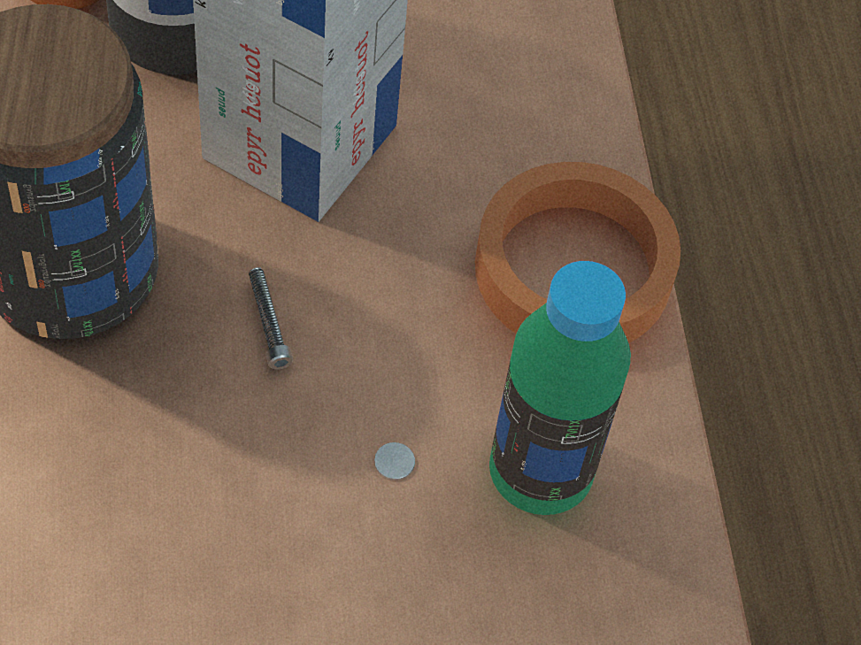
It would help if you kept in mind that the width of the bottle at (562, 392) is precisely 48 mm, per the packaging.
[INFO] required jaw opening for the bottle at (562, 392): 48 mm
